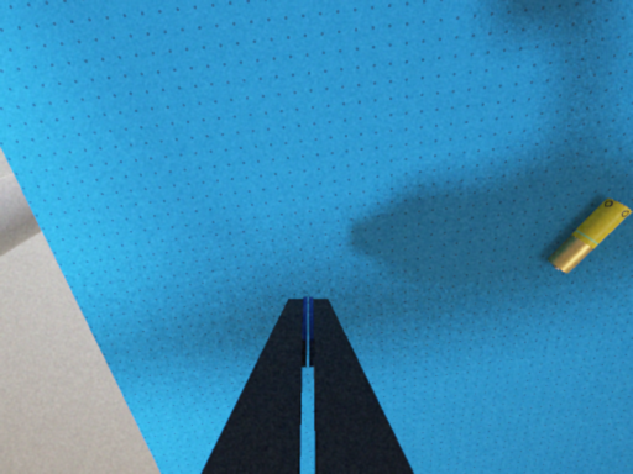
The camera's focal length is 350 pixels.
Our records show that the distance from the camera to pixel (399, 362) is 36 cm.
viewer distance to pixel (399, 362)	36 cm
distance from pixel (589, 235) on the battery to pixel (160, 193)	34.9 cm
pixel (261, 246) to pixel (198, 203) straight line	6.2 cm
